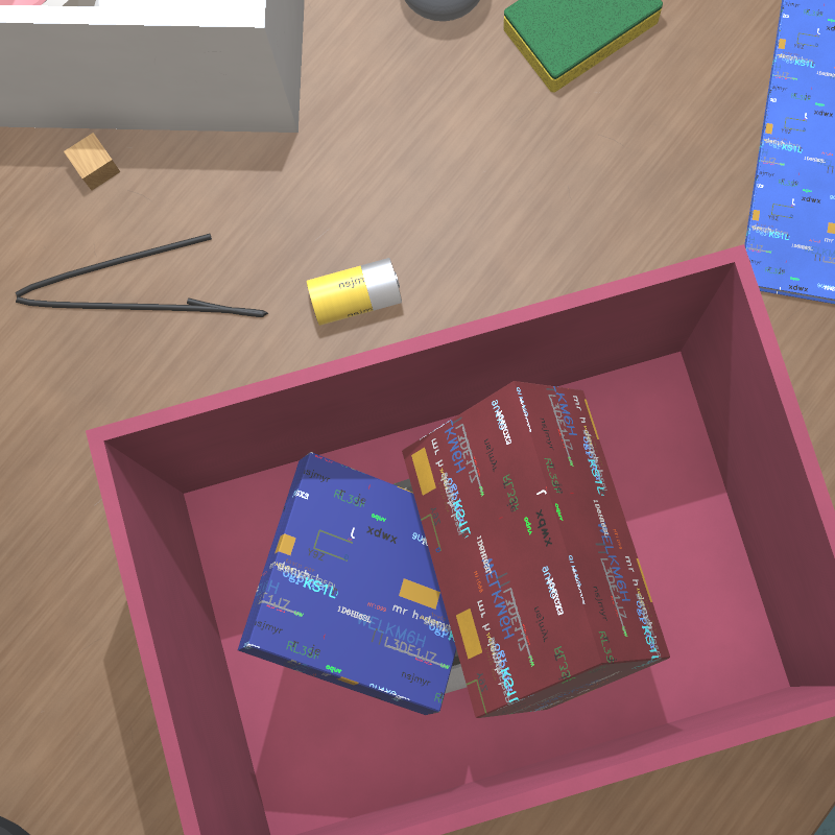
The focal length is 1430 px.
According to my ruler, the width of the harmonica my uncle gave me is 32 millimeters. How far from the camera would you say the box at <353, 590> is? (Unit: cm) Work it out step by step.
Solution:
Actual span ~ 11.4 cm
Edge pixels: (269, 551), (445, 608)
Apparent span = sqrt((445 - 269)**2 + (608 - 551)**2) = 185 px
Distance = focal length * actual span / apparent span = 1430 * 11.4 / 185 = 88.1 cm
